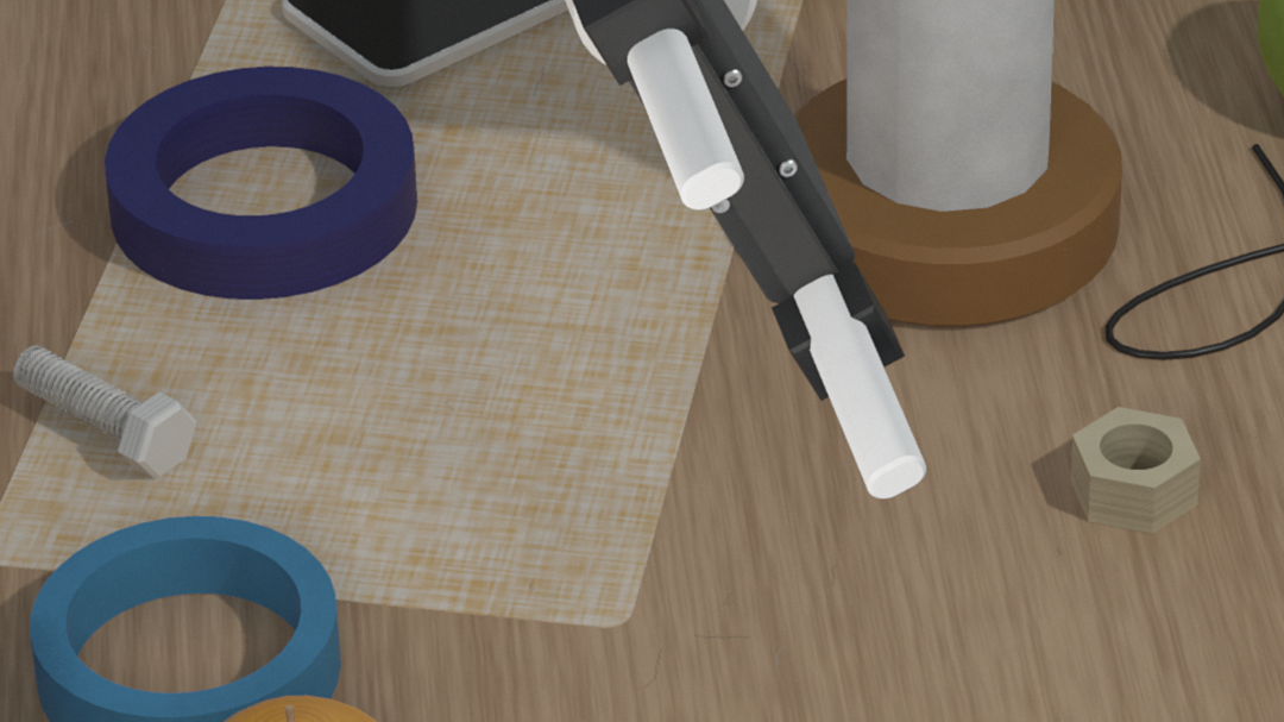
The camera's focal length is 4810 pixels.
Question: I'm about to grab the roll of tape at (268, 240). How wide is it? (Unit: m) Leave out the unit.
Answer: 0.1

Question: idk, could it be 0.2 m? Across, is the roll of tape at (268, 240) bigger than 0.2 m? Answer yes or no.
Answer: no

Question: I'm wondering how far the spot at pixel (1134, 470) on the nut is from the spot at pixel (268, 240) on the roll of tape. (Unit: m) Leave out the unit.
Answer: 0.3

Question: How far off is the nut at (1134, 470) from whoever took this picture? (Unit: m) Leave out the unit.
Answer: 1.6

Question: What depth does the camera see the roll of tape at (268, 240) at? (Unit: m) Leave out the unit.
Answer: 1.7

